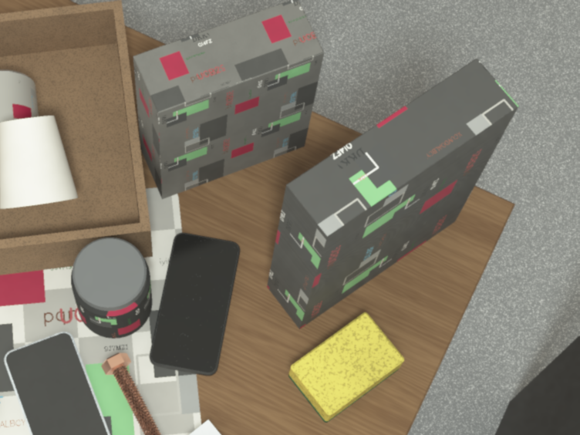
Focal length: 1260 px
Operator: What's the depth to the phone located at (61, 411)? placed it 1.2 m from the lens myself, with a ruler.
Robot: 1.2 m
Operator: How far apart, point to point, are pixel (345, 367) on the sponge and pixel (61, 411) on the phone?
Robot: 0.273 m
